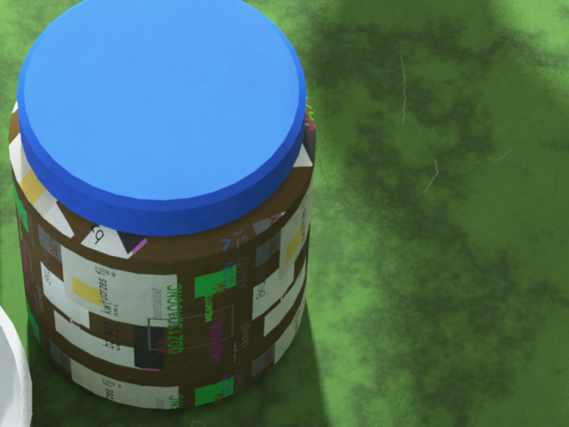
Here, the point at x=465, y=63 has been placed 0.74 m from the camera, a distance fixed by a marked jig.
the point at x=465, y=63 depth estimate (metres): 0.74
